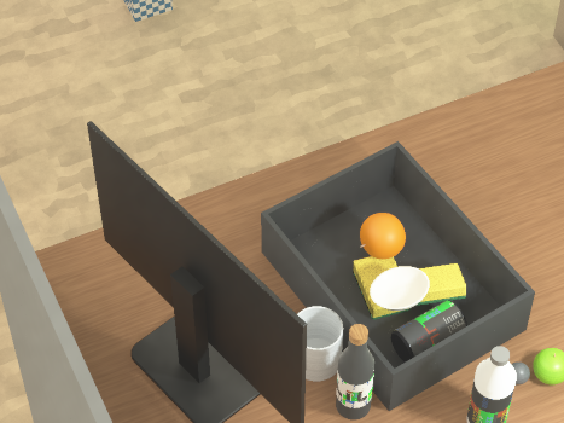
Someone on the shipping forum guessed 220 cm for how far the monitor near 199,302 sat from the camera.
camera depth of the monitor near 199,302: 250 cm
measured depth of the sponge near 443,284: 272 cm
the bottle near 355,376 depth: 254 cm
